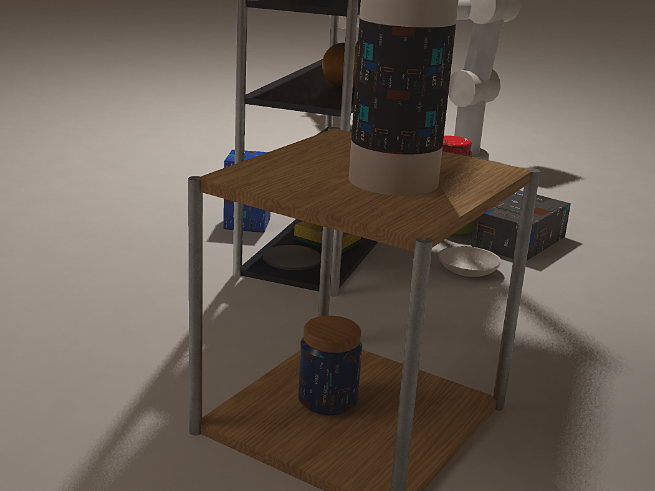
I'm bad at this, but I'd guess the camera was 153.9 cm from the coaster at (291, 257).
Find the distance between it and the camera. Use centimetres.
approx. 138.2 cm
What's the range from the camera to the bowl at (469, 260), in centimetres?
approx. 143.2 cm
